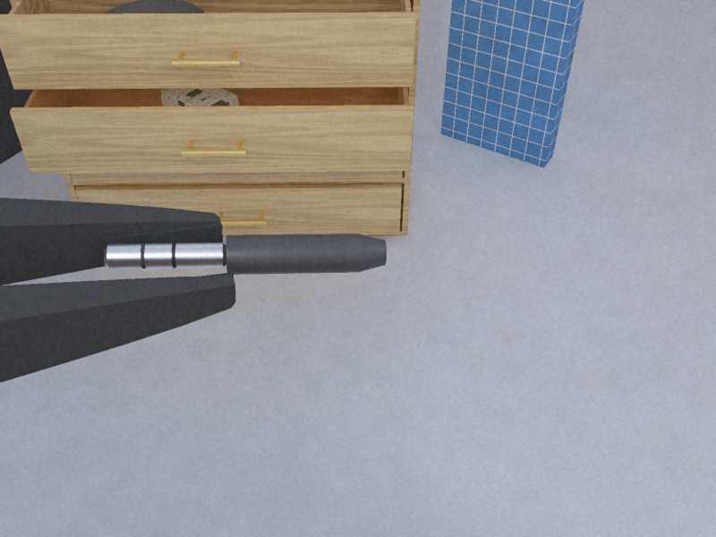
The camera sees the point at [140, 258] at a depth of 19.9 centimeters.
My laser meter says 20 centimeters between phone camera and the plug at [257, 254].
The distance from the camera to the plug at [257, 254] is 20 centimeters.
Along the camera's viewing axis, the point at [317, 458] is 126.5 centimeters out.
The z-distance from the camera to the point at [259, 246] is 20 centimeters.
